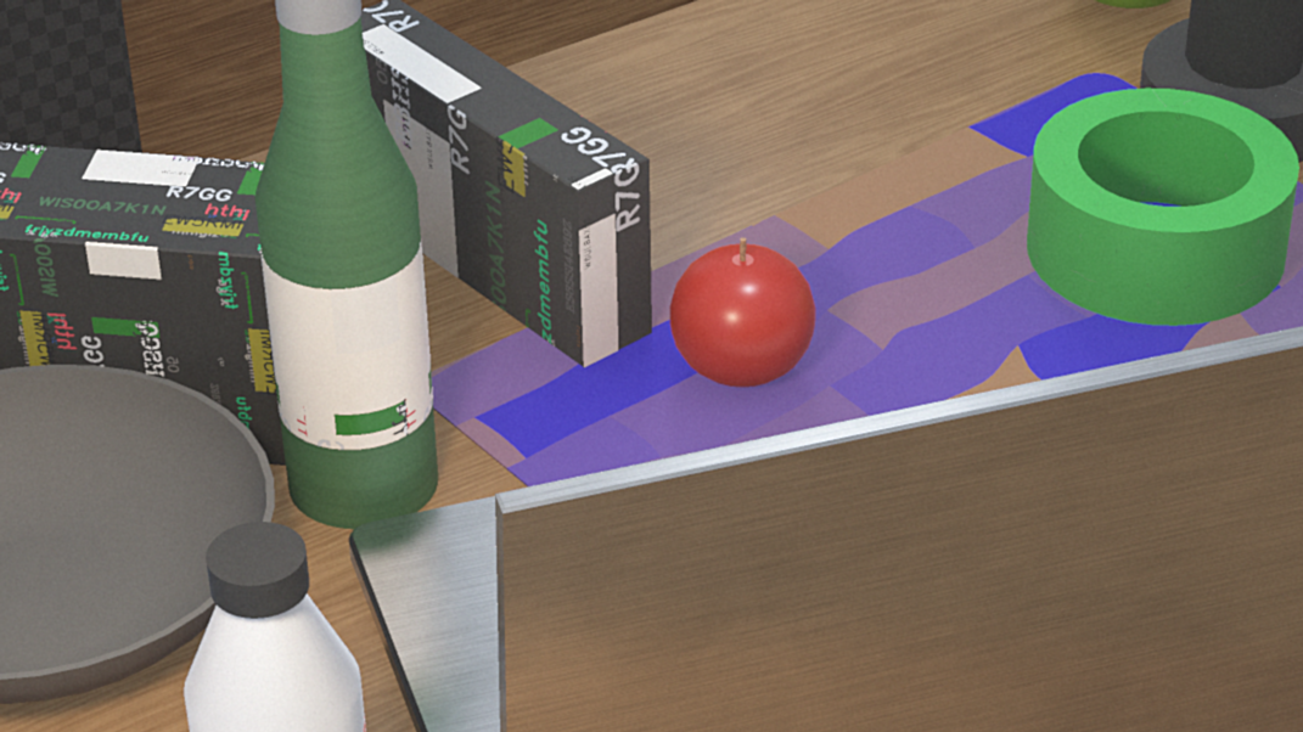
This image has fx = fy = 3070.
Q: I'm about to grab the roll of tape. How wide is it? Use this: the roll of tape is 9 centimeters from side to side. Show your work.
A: True span = 9.0 cm, as given
There's nothing to calculate: the width is 9.0 cm.
